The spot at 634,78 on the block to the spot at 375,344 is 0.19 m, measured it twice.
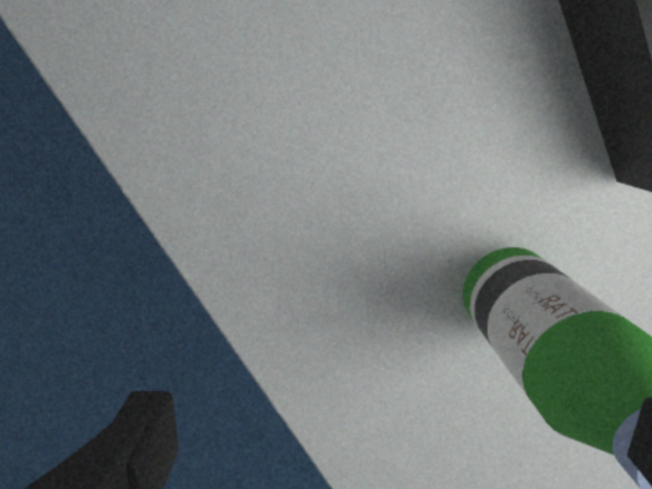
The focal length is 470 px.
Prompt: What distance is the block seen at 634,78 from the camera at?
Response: Approx. 0.204 m

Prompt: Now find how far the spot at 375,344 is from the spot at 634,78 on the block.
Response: 0.19 m

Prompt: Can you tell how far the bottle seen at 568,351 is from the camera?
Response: Approx. 0.178 m

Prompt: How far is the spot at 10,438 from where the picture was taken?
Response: Approx. 1.353 m

